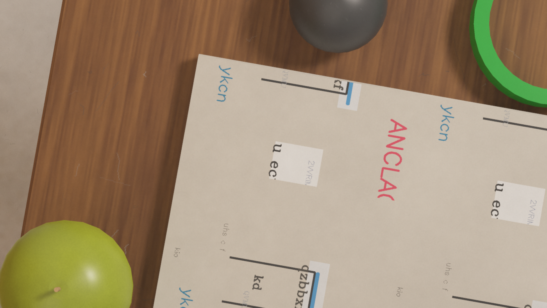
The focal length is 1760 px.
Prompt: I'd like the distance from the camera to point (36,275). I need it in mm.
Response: 966

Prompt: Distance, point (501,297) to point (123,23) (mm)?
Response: 273

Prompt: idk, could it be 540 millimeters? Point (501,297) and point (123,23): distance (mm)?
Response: 273

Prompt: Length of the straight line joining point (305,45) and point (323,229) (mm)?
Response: 110

